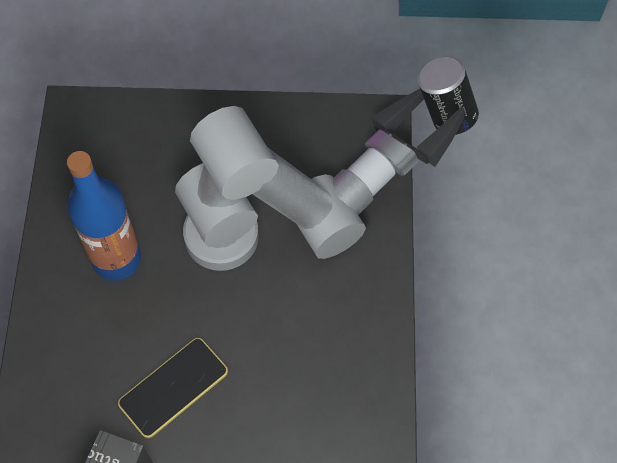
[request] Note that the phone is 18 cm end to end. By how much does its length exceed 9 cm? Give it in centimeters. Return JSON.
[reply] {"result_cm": 9}
